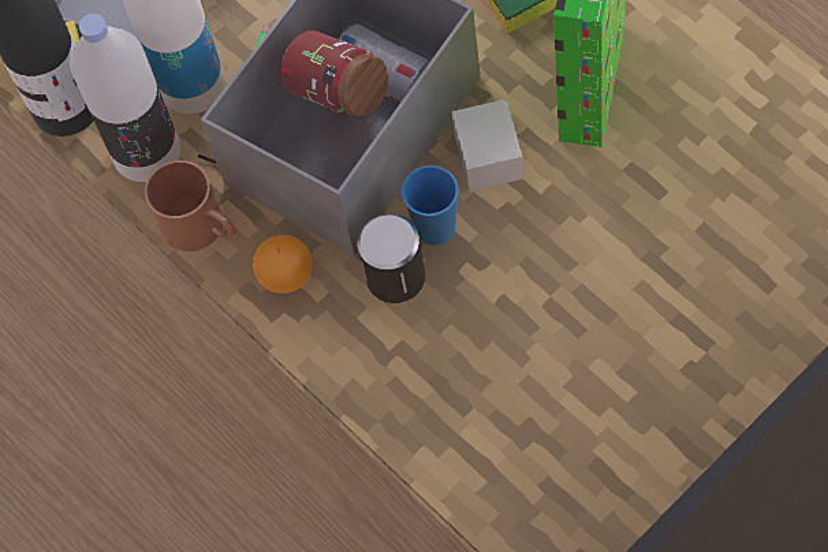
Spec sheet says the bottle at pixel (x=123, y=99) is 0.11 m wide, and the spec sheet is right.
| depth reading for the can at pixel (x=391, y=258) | 3.07 m |
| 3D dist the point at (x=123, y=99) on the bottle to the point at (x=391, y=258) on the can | 0.47 m |
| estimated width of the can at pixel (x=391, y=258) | 0.09 m |
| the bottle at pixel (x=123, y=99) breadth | 0.11 m |
